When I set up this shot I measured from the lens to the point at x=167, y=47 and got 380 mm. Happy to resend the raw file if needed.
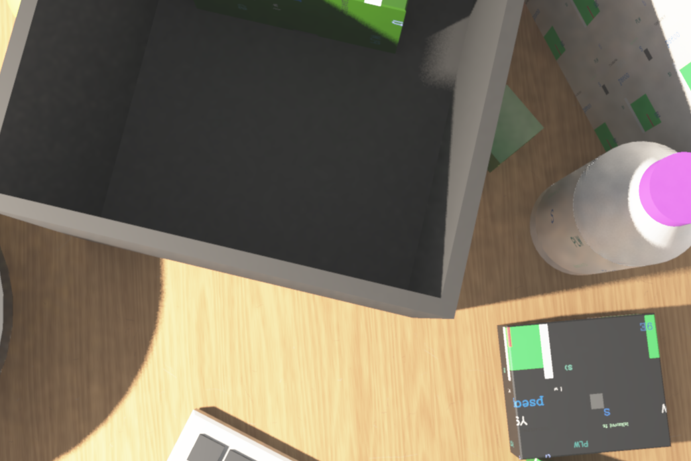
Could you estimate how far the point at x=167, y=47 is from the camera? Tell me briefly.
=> The depth is 380 mm.
